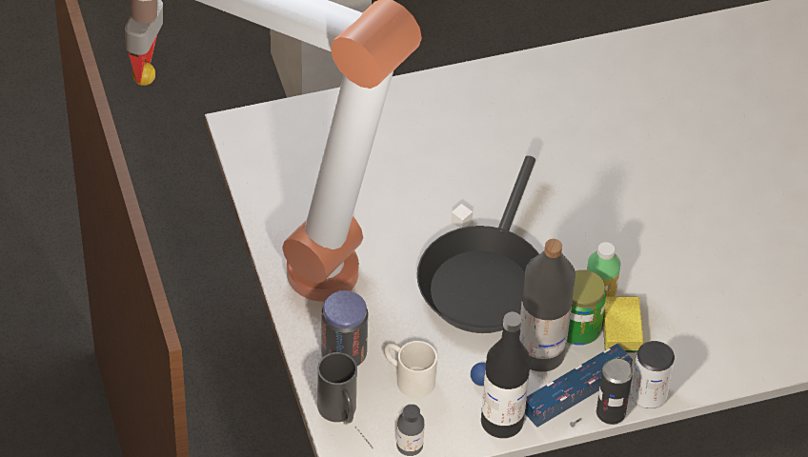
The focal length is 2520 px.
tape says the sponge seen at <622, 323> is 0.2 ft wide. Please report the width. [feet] The answer is 0.2 ft.
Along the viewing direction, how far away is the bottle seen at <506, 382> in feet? The depth is 12.5 ft.
